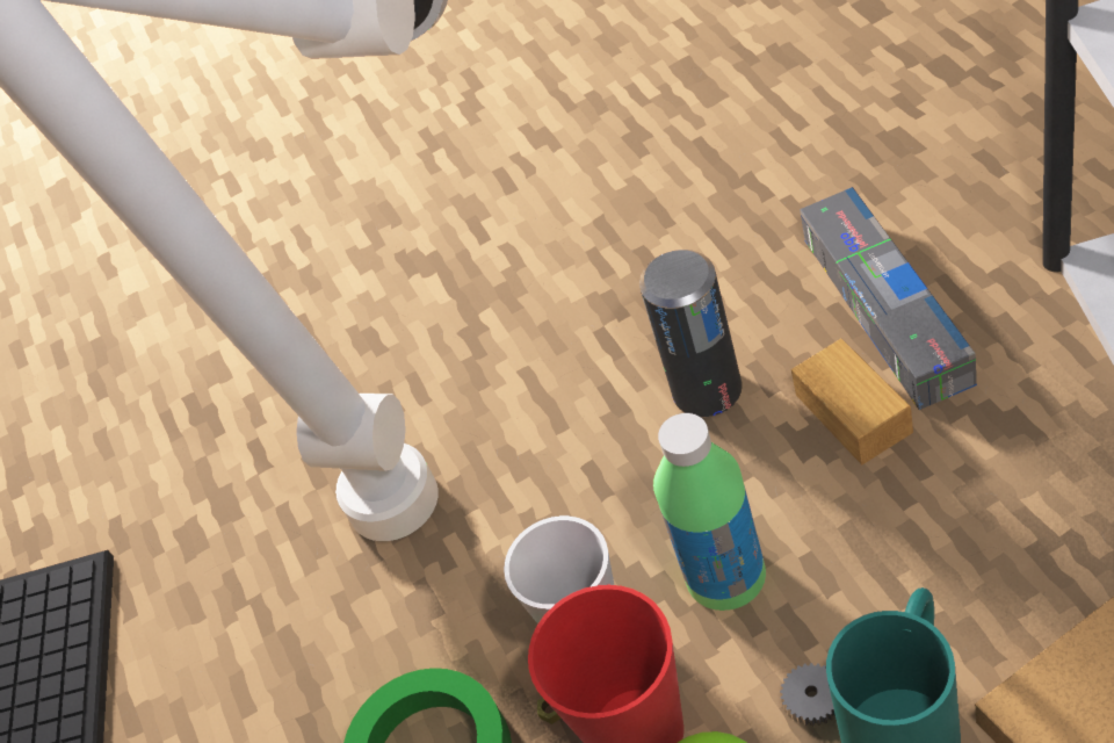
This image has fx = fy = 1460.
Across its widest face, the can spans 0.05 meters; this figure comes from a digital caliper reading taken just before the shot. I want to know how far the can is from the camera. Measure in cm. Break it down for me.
True size ≈ 5.0 cm (your figure)
Endpoints: (655, 342), (727, 324)
Size in pixels = √((727 − 655)² + (342 − 324)²) = 74 px
Depth = focal length × true size / size in pixels = 1460 × 5.0 / 74 = 98.6 cm
